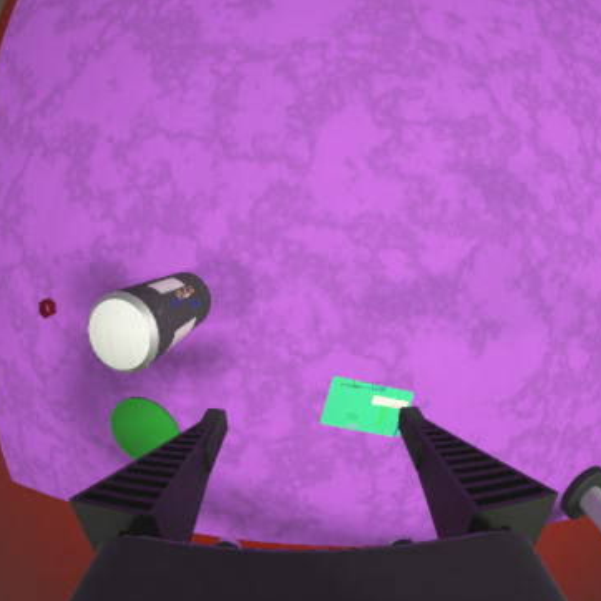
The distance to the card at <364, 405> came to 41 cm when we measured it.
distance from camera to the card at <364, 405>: 41 cm
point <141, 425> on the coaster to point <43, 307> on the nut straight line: 20 cm
